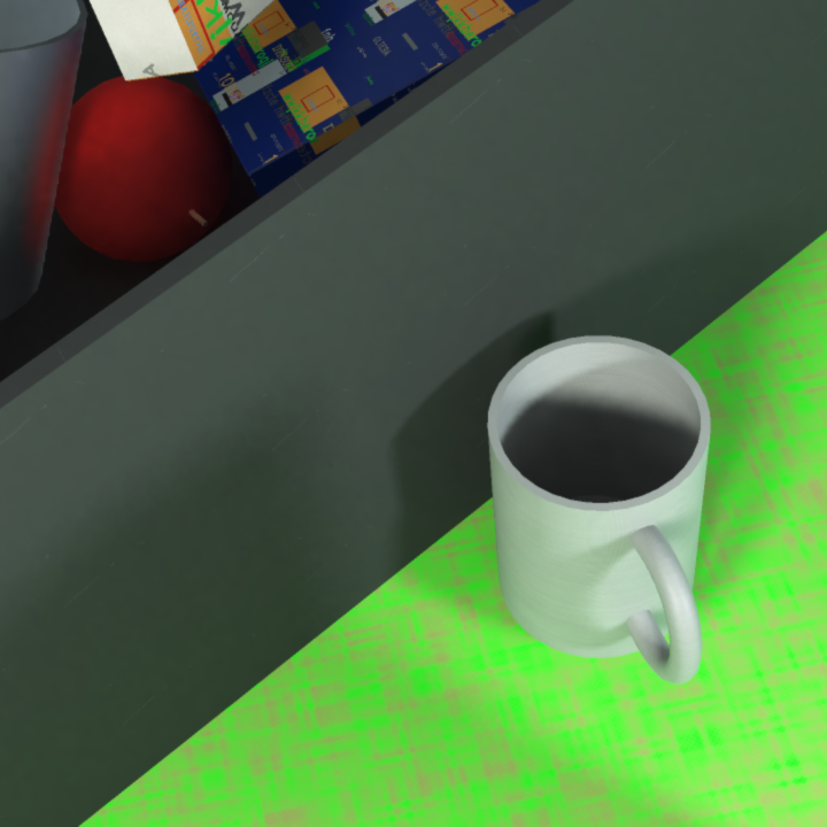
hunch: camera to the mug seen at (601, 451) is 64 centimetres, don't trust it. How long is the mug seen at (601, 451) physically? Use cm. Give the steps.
Distance ≈ 57.8 cm
Edge pixels: (590, 656), (602, 336)
Apparent size = √((602 − 590)² + (656 − 336)²) = 320 px
Focal length ≈ 1650 px
True size = distance × apparent size / focal length = 57.8 × 320 / 1650 = 11.2 cm
